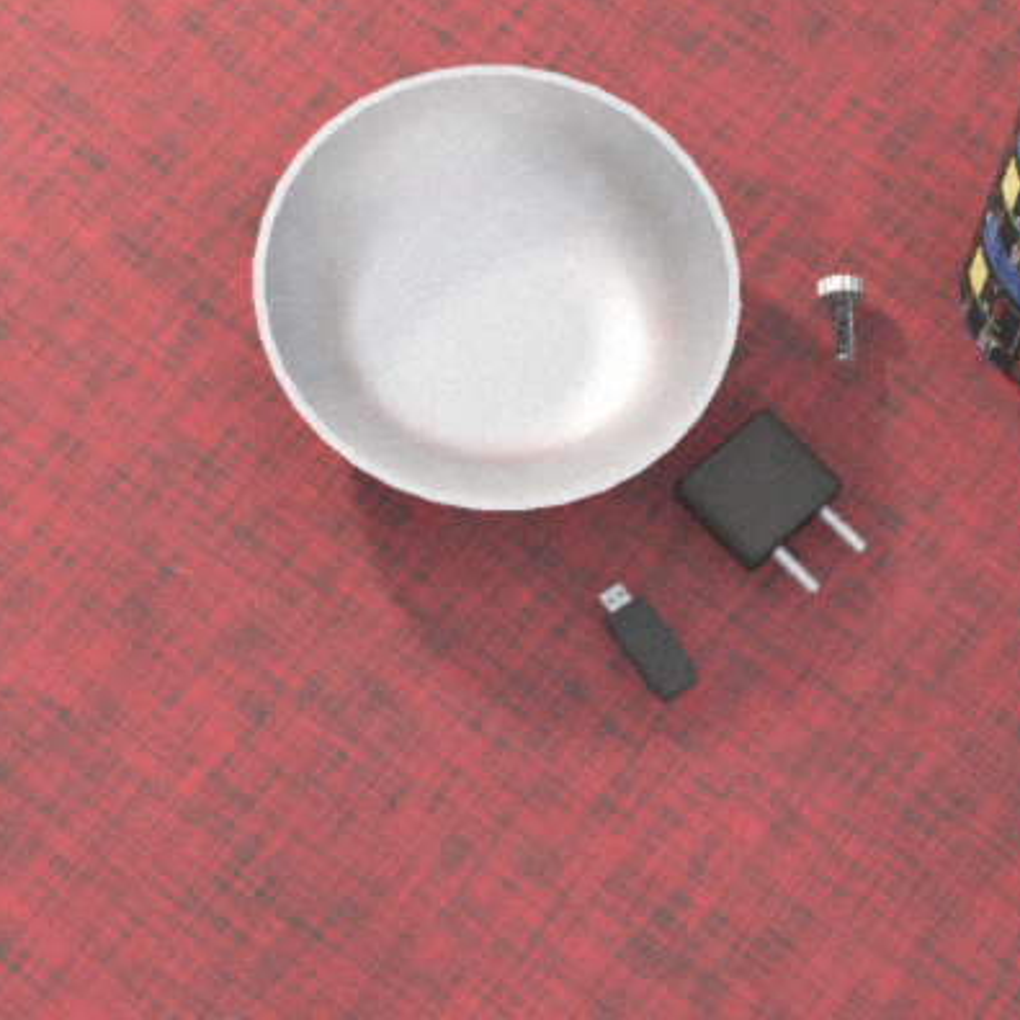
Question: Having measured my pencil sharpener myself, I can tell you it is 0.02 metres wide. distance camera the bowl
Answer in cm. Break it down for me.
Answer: Physical span: about 13.9 cm
Edge pixels: (256, 287), (737, 287)
Apparent span = 737 - 256 = 481 px
Focal length: about 4910 px
Depth = focal length * physical span / apparent span = 4910 * 13.9 / 481 = 141.9 cm
